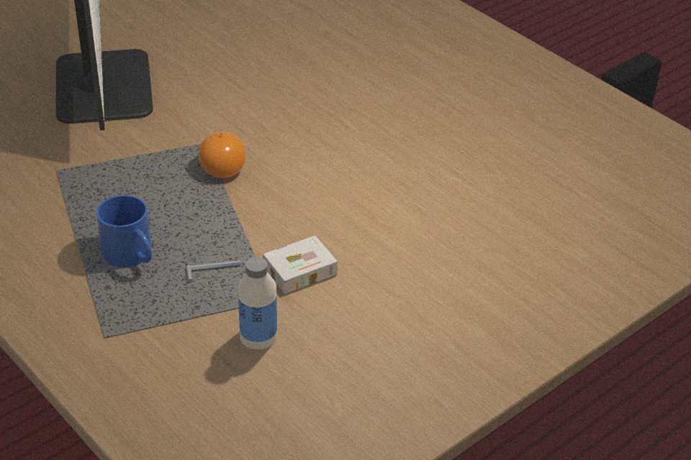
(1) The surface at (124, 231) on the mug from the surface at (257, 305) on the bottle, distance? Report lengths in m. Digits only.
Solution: 0.27
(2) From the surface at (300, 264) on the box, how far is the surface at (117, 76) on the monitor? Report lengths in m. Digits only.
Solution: 0.63
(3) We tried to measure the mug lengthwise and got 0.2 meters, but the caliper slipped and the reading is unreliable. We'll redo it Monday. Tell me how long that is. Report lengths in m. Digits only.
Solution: 0.11
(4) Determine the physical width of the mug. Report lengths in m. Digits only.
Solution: 0.07
